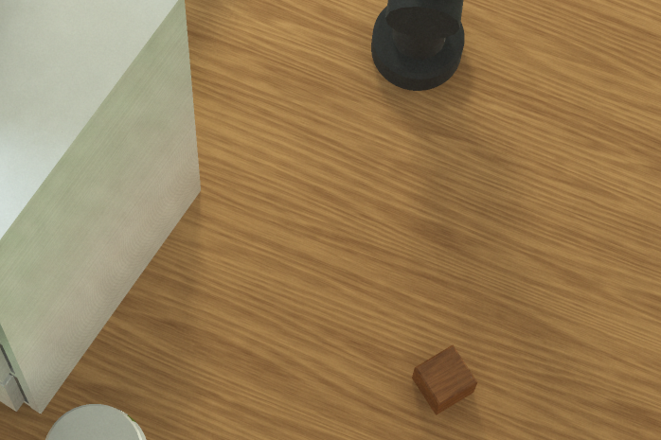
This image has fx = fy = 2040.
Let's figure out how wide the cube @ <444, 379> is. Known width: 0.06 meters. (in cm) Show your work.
Actual size ≈ 6.0 cm (your figure)
There's nothing to calculate: the width is 6.0 cm.
